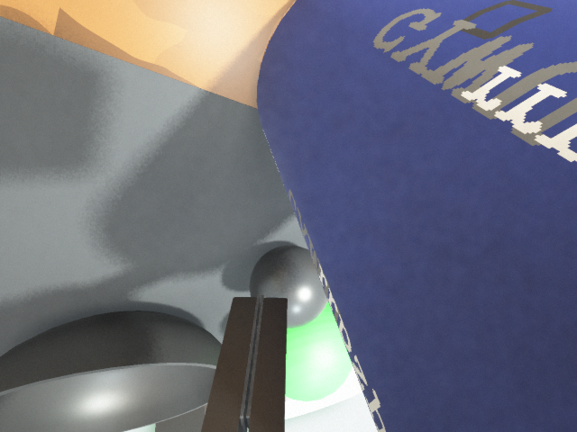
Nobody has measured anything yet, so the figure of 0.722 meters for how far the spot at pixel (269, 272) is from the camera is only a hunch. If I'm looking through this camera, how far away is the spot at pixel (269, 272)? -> Approximately 0.127 meters.
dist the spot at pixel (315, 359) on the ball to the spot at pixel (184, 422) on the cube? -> They're about 0.279 meters apart.
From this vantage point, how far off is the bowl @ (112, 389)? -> It's about 0.196 meters away.
